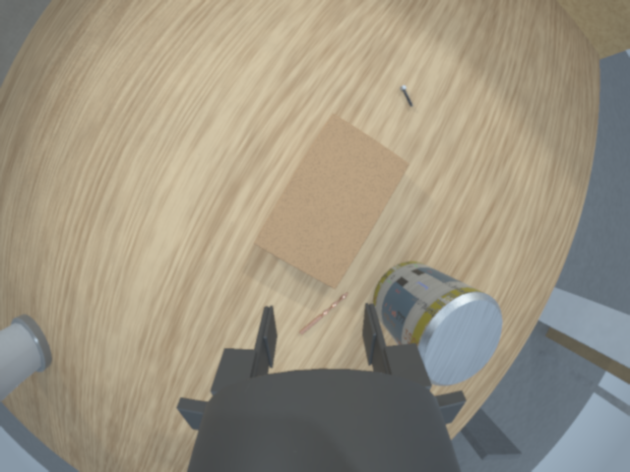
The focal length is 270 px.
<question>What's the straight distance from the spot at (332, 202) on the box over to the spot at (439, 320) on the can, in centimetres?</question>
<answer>12.1 centimeters</answer>
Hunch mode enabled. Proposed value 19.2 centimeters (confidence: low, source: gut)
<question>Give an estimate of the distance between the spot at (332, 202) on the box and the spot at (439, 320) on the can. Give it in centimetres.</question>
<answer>12.1 centimeters</answer>
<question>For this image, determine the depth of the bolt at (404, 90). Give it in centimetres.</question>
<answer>23.3 centimeters</answer>
